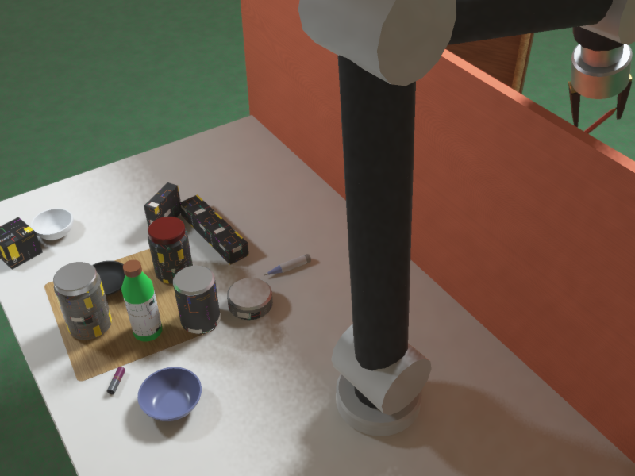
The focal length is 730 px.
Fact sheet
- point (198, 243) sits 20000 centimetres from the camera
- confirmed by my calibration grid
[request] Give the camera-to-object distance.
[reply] Roughly 151.8 centimetres. The 20000 centimetres figure must have the wrong number or unit.
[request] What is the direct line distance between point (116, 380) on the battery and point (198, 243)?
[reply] 37.5 centimetres
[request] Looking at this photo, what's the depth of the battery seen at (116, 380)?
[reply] 123.8 centimetres
